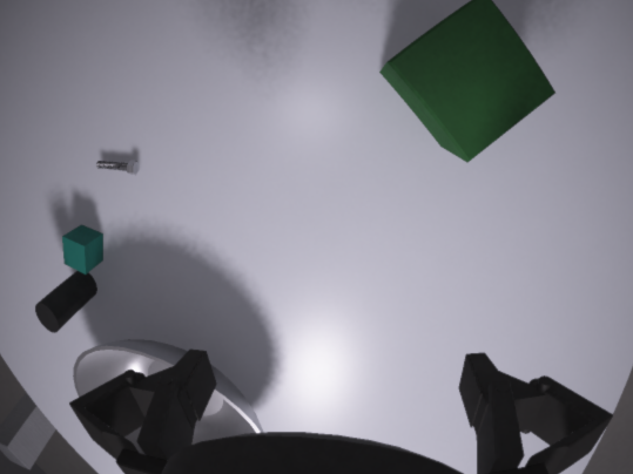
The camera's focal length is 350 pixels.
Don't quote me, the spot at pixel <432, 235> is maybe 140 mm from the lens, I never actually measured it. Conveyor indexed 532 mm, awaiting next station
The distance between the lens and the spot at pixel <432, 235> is 188 mm.
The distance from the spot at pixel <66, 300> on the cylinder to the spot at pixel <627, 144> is 384 mm.
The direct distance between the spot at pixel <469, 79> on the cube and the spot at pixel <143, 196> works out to 188 mm.
